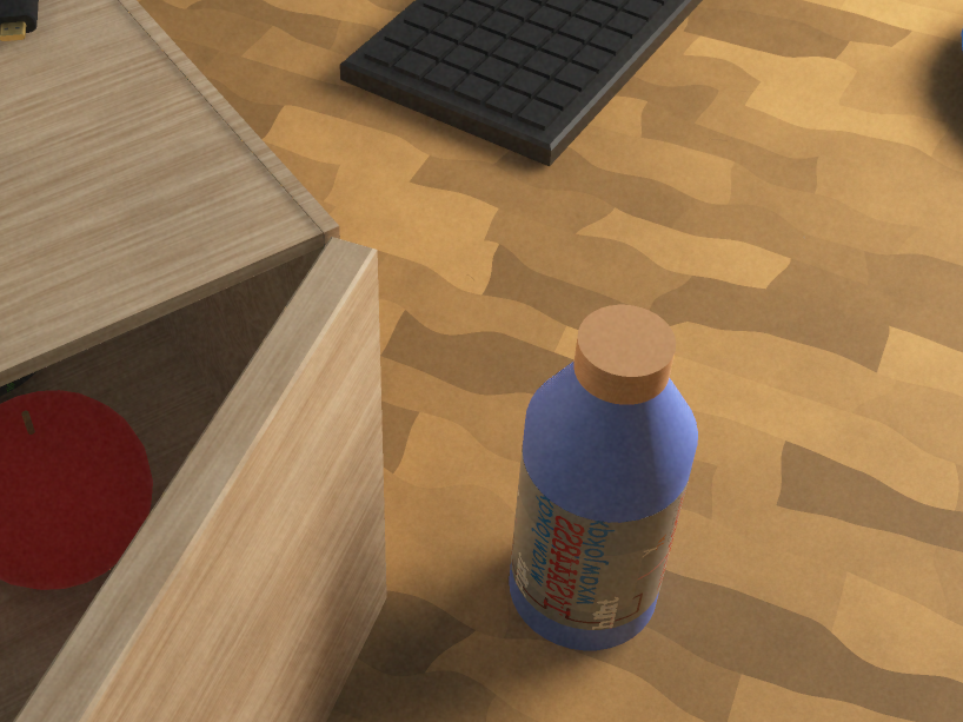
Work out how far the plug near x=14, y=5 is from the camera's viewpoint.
About 0.433m
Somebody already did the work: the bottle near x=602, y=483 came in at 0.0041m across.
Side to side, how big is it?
About 0.054m, going by the photo. Is 0.0041m a typo?
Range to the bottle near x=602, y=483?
About 0.419m
